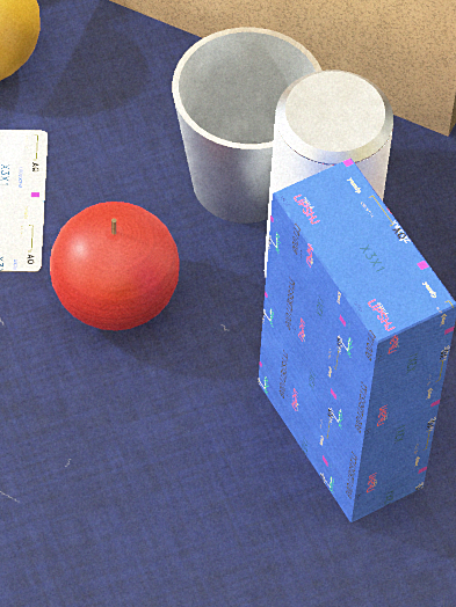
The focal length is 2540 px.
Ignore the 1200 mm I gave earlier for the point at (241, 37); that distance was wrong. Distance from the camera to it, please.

About 1235 mm

